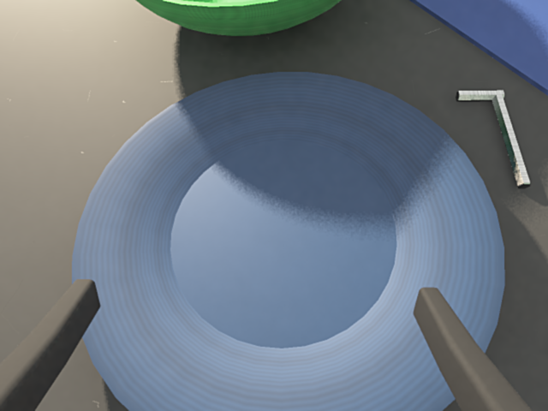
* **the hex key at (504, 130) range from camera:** 20.7 cm
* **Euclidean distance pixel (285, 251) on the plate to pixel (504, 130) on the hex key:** 14.1 cm
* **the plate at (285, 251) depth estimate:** 18.2 cm
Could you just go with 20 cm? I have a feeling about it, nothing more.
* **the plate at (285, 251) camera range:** 18.2 cm
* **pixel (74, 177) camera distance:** 21.8 cm
